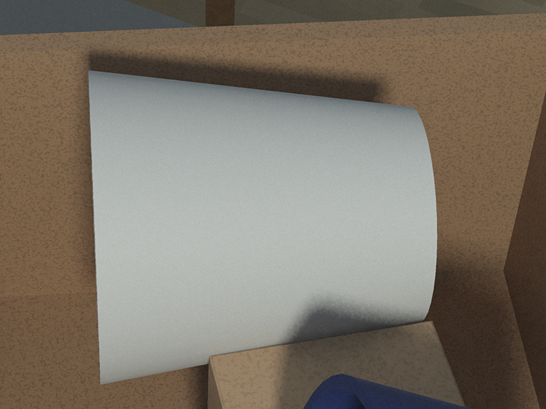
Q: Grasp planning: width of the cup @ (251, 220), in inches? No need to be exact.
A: 4 inches.
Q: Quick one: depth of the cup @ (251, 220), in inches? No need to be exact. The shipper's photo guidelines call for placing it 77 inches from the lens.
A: 16 inches.
